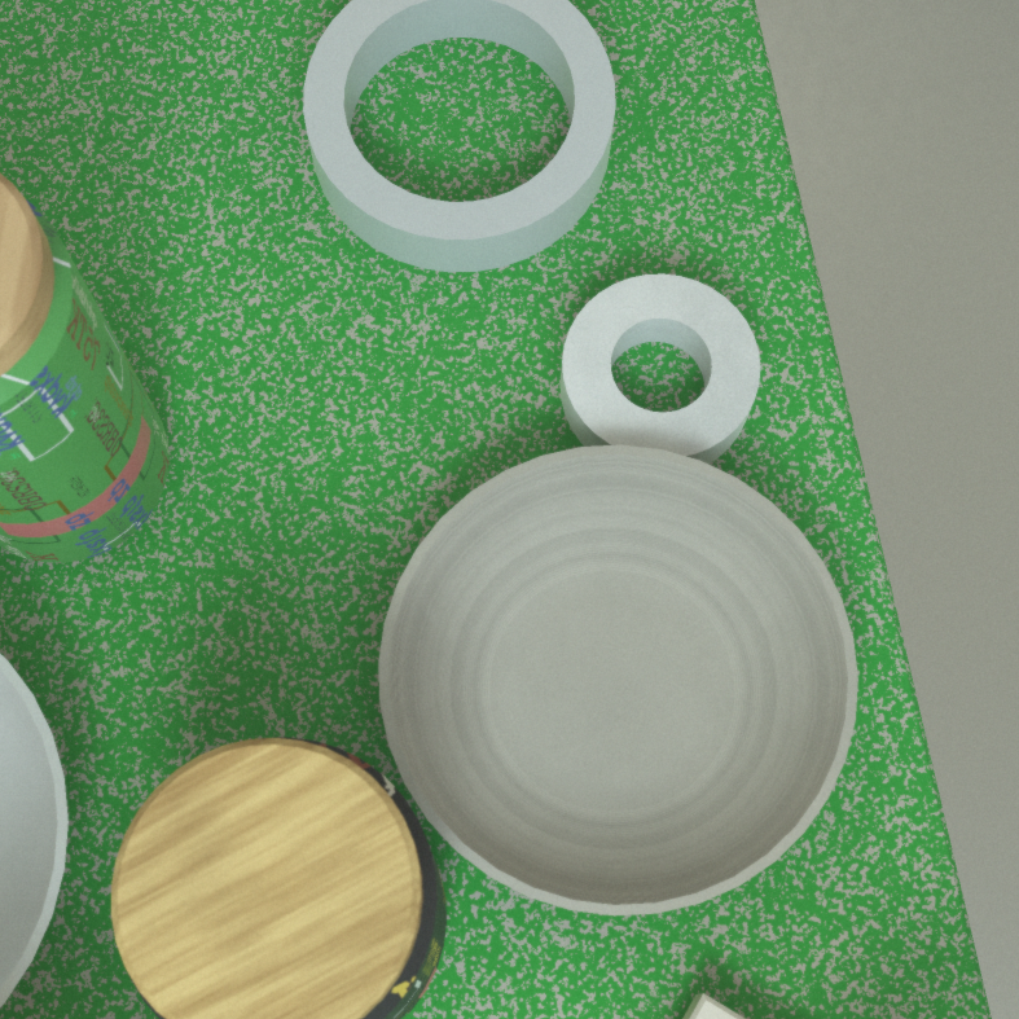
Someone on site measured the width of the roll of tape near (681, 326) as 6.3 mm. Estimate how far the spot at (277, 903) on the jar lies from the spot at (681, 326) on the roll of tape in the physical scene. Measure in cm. 23.7 cm or so.
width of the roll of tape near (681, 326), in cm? I think there's been a mix-up: it looks like 6.3 cm, not 6.3 mm.
